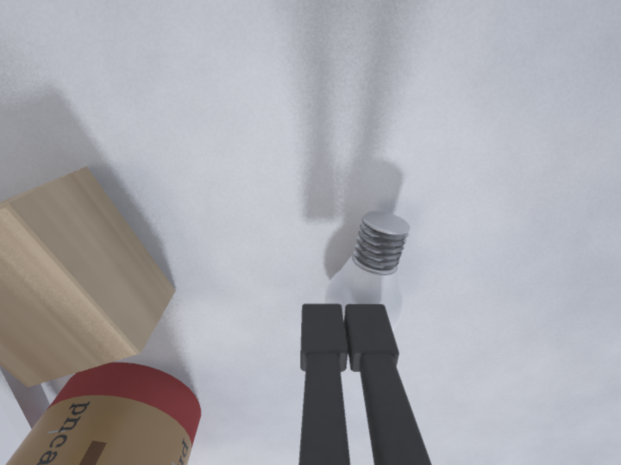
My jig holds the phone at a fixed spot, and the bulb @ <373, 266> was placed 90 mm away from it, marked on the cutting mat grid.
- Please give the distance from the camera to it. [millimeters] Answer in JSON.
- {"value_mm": 90}
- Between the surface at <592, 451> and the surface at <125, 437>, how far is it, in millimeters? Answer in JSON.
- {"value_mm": 228}
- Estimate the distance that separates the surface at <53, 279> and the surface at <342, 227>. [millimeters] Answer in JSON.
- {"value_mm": 78}
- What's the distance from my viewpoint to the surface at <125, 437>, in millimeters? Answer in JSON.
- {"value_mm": 109}
